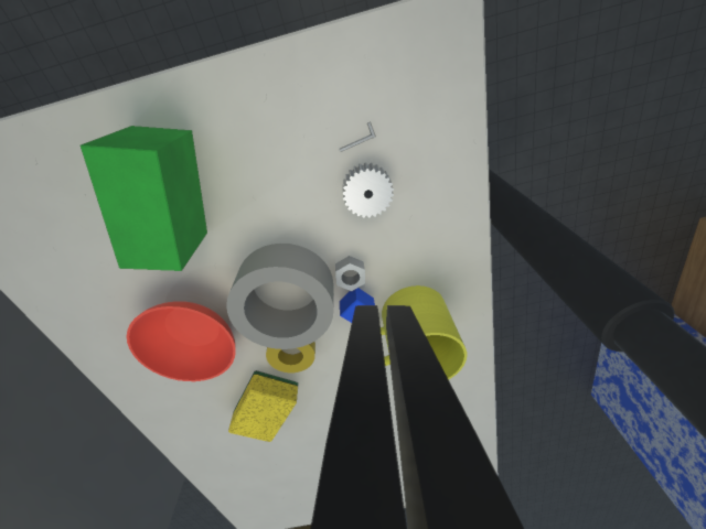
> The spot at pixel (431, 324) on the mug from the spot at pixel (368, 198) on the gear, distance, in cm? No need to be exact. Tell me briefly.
Around 14 cm, point to point.
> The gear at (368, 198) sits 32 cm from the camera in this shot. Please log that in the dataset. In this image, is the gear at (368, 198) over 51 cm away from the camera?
Nope.
